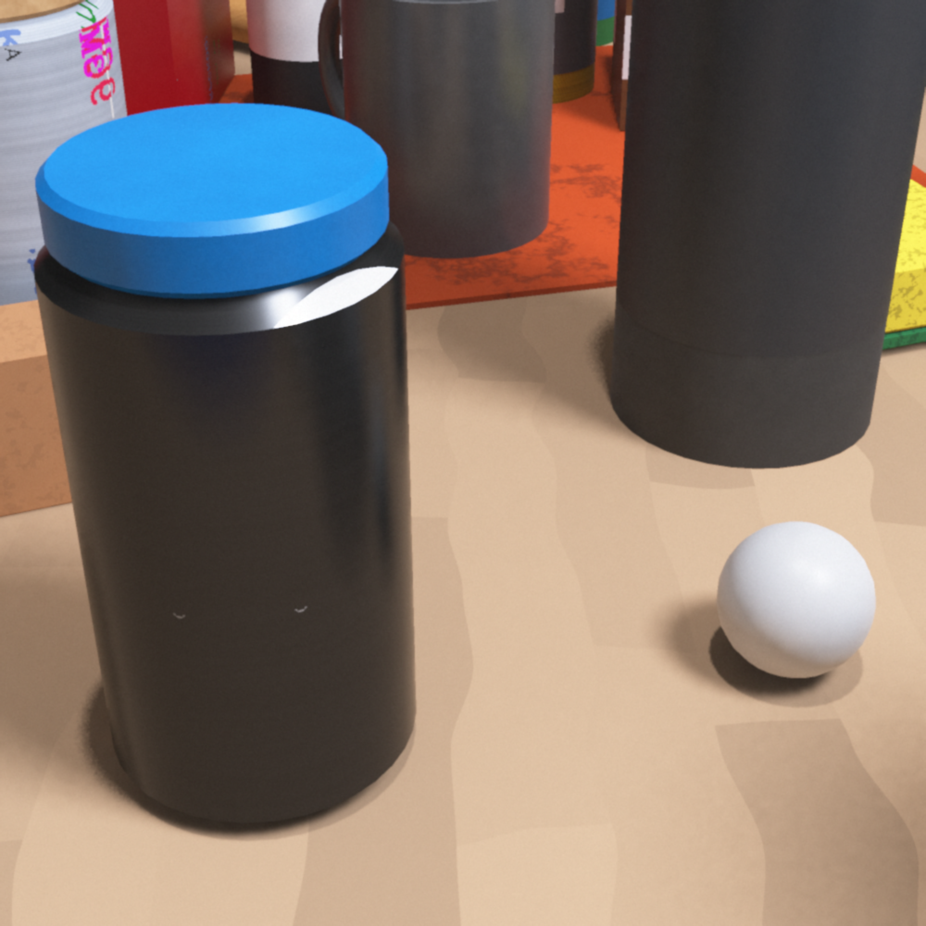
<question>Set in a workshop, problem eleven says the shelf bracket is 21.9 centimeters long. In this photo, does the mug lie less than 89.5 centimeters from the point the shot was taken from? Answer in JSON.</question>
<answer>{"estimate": true}</answer>
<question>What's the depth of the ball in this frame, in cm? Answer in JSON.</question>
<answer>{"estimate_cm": 36.5}</answer>
